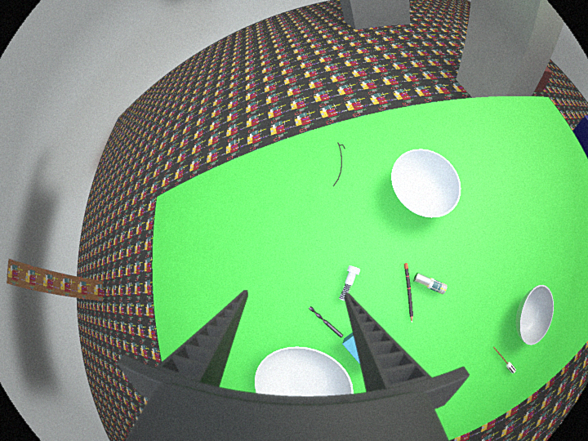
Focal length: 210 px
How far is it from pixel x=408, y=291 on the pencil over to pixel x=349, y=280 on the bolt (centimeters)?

12 centimetres.

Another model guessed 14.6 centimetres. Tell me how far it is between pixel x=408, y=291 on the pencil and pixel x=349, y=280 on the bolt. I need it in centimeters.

12 centimetres.

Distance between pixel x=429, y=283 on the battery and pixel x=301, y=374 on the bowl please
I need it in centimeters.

31.5 centimetres.

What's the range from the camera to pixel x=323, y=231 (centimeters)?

43.9 centimetres.

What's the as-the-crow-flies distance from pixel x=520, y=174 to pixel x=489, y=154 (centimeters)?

11.4 centimetres.

